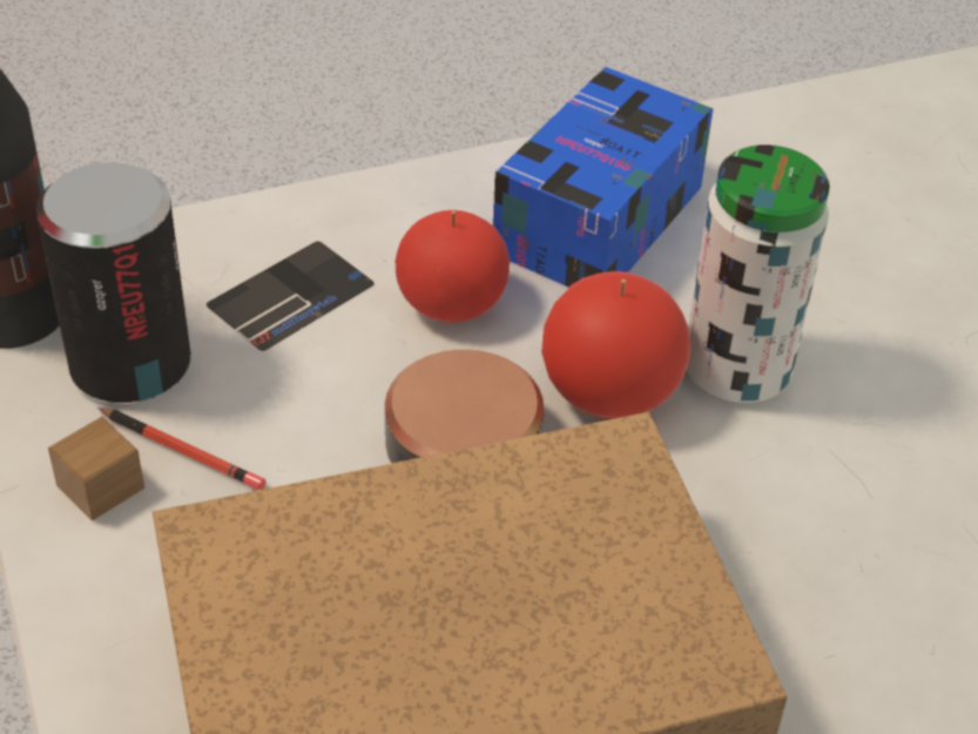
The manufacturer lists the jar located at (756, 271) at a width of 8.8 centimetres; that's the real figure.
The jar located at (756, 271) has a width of 8.8 centimetres.
